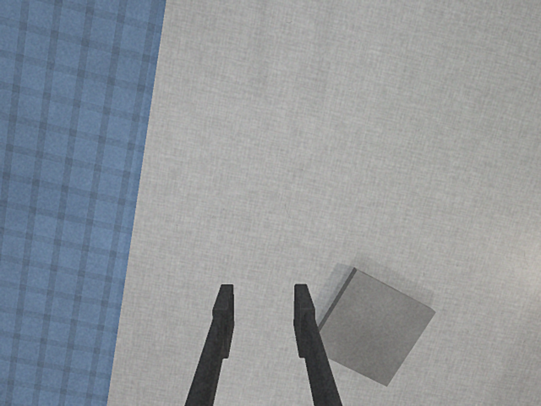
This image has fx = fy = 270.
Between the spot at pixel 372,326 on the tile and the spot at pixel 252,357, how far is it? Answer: 9.4 centimetres
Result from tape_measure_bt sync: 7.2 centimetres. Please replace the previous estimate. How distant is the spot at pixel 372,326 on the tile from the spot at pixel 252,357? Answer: 7.2 centimetres
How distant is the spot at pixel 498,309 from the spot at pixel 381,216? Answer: 9.3 centimetres
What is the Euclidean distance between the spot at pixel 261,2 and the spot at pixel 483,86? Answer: 12.3 centimetres
